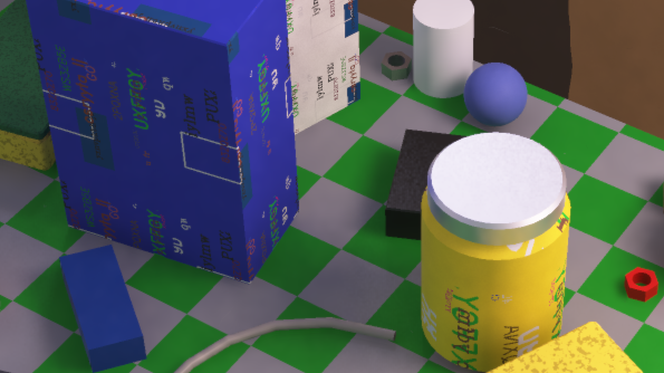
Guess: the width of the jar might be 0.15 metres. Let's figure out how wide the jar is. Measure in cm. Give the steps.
Distance: about 95.3 cm
Opposite edges: (421, 252), (566, 252)
Apparent span = 566 - 421 = 145 px
Focal length: about 1930 px
Physical span = distance * apparent span / focal length = 95.3 * 145 / 1930 = 7.2 cm
